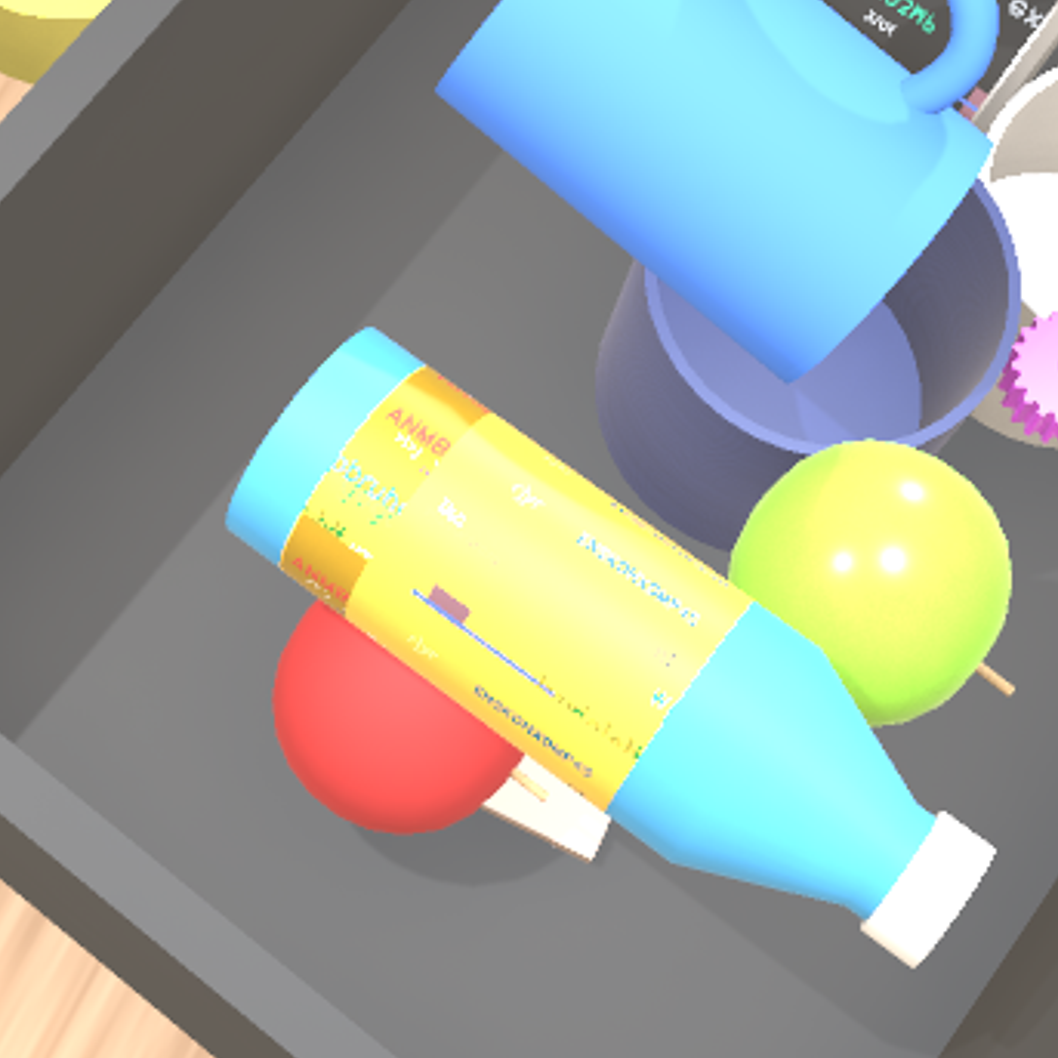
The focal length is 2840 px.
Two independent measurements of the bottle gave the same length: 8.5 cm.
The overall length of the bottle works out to 8.5 cm.
